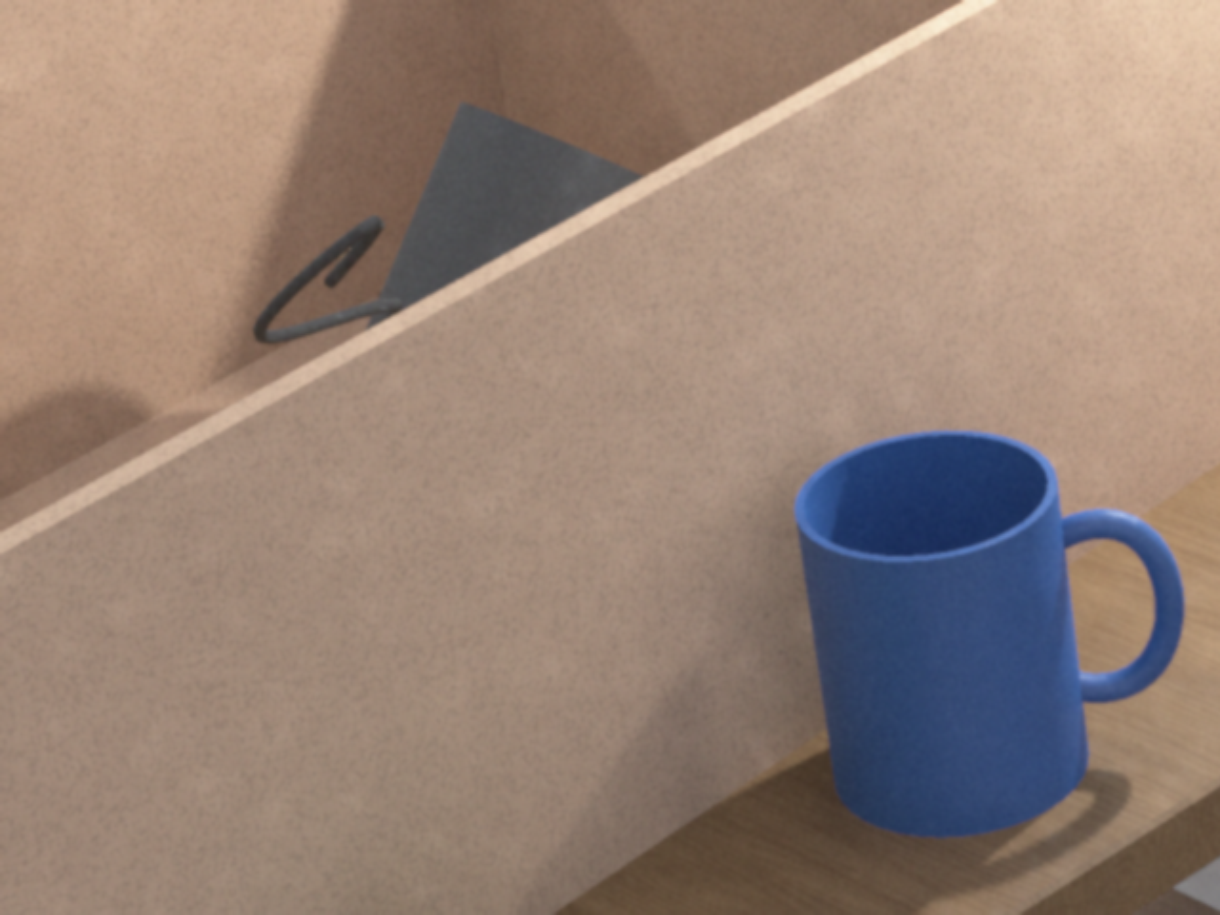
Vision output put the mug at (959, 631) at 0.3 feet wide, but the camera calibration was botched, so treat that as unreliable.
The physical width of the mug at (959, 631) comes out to 0.4 feet.
